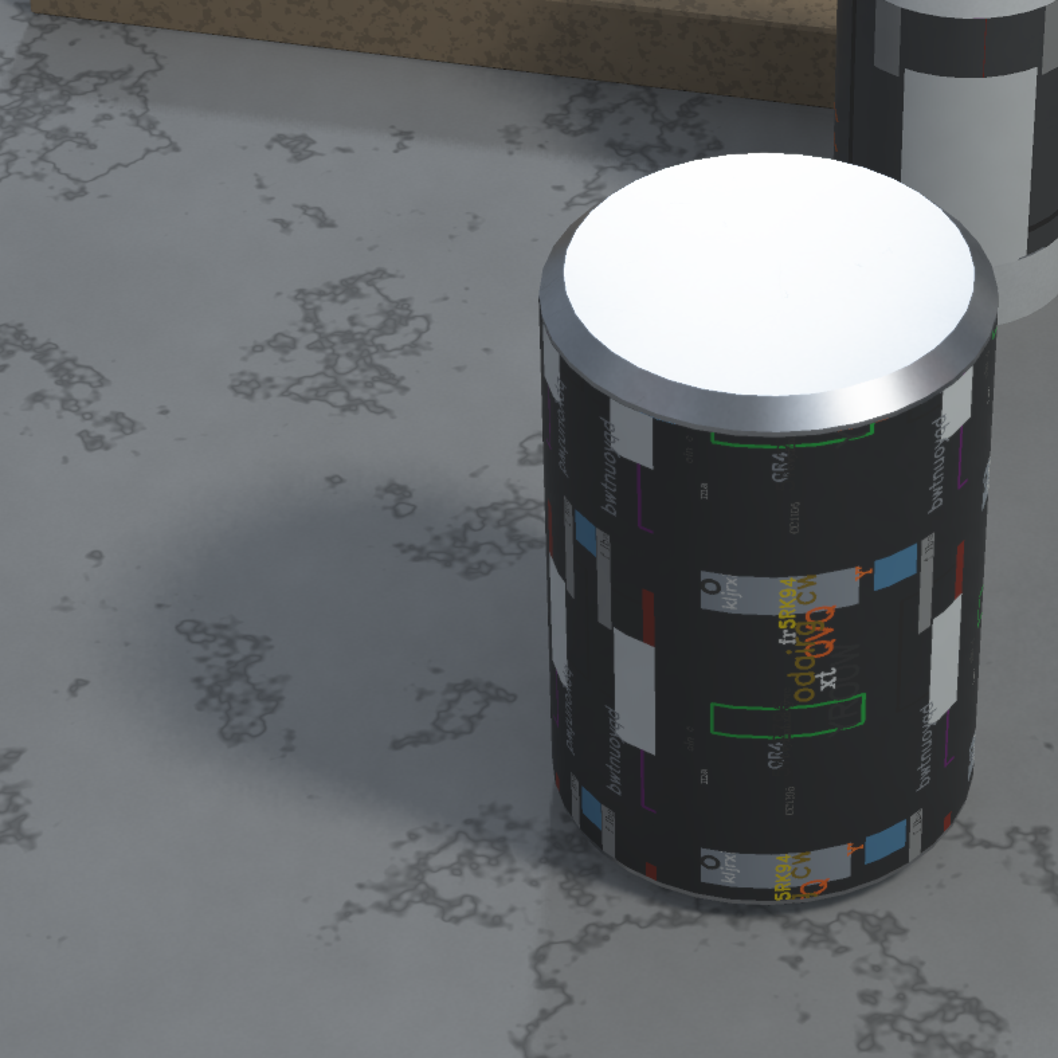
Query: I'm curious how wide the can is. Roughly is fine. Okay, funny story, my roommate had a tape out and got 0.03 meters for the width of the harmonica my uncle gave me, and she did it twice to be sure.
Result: That'd be about 0.07 meters.
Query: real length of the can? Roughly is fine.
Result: My estimate is 0.13 meters.
